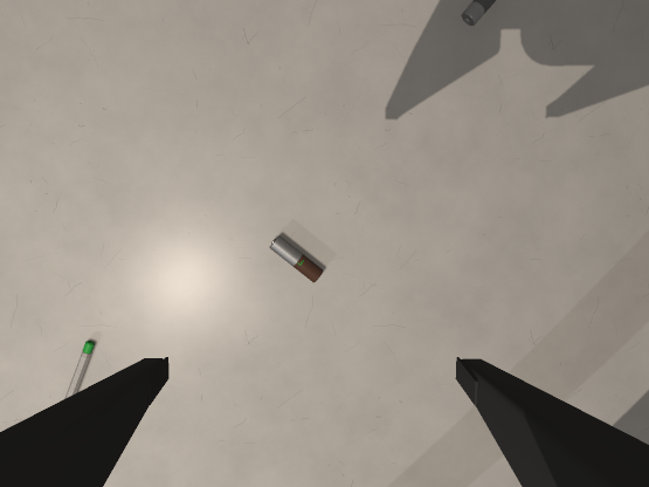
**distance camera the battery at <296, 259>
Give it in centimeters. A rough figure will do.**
43 cm

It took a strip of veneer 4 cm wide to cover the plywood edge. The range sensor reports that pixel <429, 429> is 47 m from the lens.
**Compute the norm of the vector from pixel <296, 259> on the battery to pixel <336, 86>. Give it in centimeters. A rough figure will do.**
15 cm

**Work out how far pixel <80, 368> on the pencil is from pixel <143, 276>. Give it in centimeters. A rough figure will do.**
10 cm

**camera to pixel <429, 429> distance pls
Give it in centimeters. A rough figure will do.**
I think there's been a mix-up: it looks like 47 cm, not 47 m.

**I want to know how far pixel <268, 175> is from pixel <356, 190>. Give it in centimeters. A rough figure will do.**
8 cm

